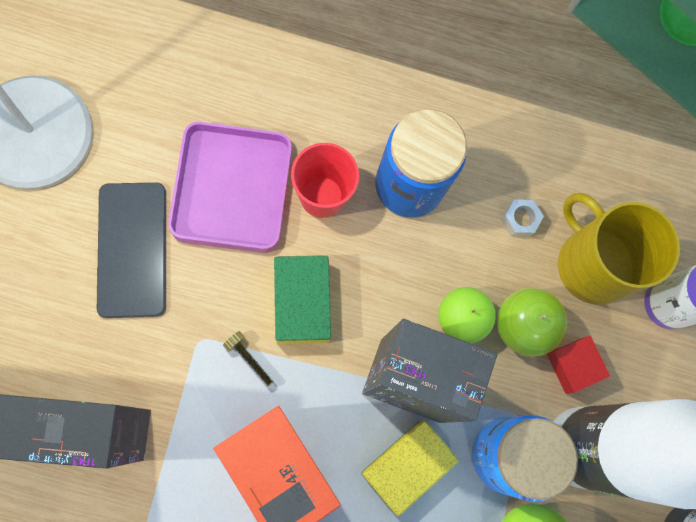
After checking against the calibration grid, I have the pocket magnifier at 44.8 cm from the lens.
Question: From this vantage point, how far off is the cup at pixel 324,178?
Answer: Close to 92.9 cm.

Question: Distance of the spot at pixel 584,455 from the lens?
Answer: Close to 77.1 cm.

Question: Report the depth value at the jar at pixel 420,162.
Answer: 79.8 cm from the camera.

